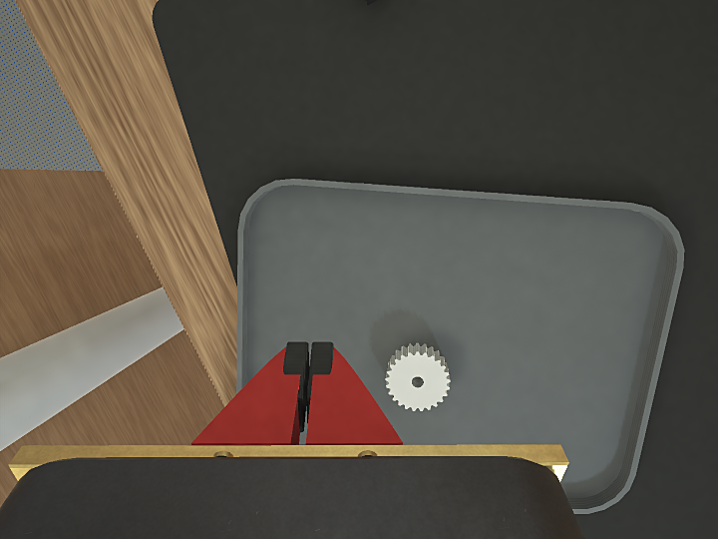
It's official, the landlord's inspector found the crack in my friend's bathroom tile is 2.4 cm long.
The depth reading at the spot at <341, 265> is 33.3 cm.
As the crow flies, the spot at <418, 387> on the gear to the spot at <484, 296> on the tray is 8.3 cm.
